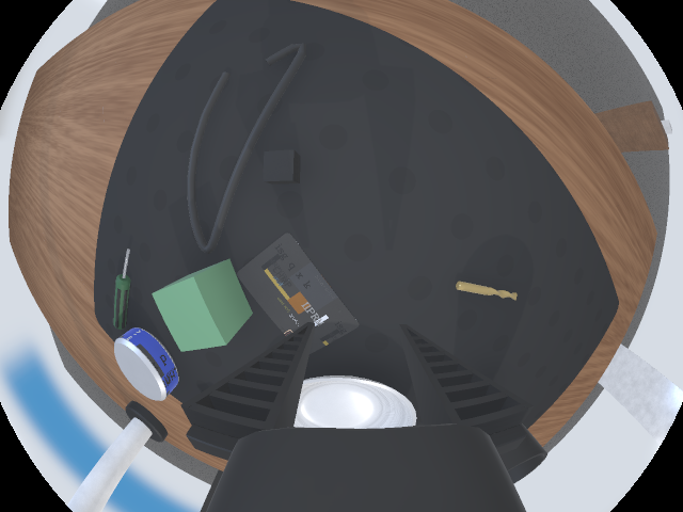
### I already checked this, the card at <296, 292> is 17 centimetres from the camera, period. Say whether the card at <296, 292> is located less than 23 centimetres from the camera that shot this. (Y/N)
Y

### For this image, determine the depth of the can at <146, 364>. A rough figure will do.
~16 centimetres

